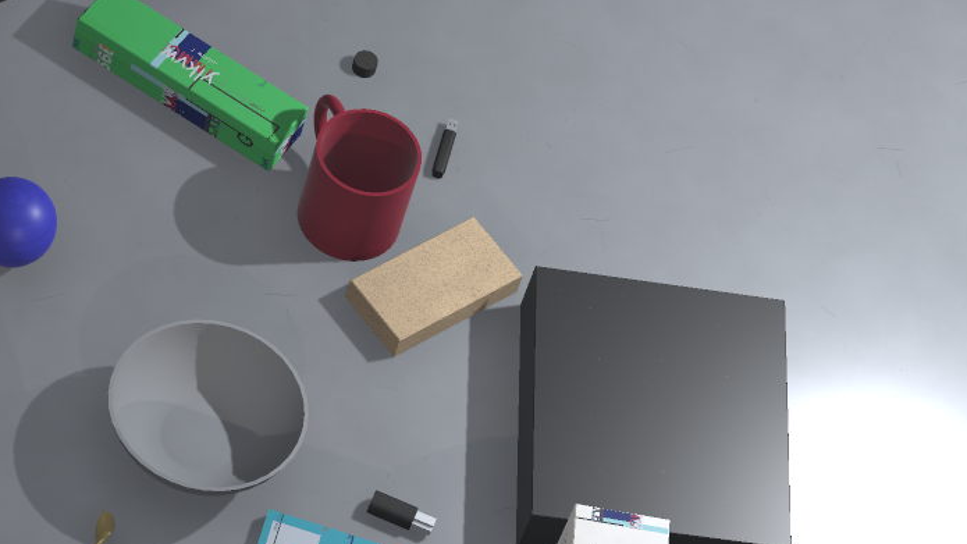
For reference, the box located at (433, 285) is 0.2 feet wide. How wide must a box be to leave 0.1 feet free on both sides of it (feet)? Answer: 0.4
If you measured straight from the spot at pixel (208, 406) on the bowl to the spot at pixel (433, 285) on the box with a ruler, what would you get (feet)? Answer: 0.6
